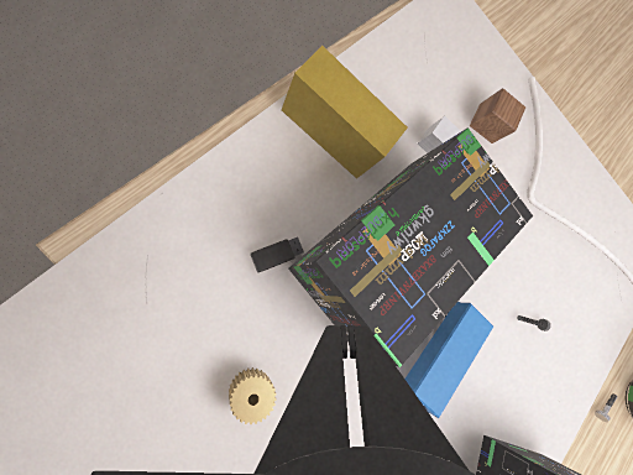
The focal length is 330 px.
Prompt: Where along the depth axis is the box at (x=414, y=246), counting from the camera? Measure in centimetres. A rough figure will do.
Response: 22

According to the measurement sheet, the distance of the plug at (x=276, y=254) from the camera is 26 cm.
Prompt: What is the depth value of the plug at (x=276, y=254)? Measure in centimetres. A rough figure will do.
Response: 26

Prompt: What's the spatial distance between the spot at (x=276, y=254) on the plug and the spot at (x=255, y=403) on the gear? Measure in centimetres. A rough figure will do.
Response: 11

